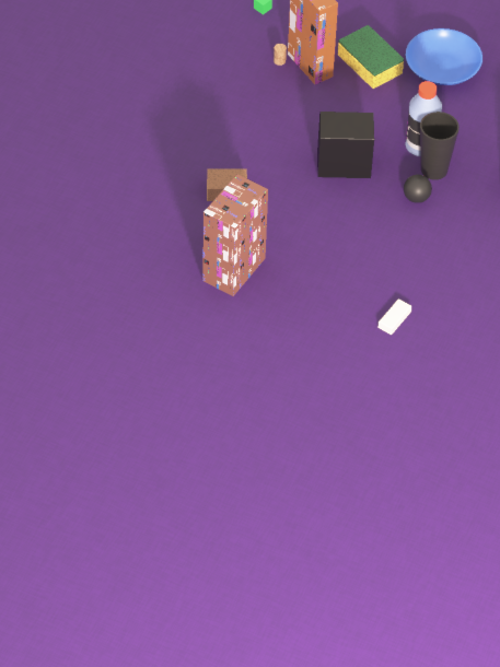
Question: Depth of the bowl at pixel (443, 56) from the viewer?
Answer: about 4.31 m

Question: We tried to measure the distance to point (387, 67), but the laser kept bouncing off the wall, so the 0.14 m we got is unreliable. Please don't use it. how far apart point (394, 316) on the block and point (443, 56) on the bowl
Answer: about 0.61 m

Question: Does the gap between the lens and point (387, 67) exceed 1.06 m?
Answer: yep

